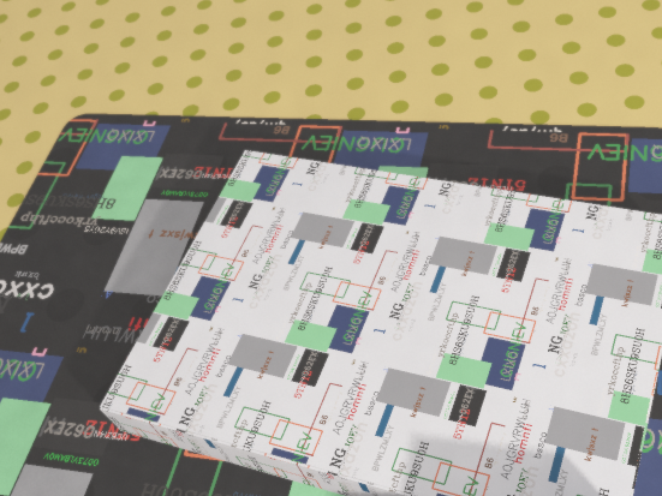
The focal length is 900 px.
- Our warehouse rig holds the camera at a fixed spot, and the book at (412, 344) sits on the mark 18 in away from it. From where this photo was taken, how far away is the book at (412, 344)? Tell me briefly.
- I'll go with the given 18 in.
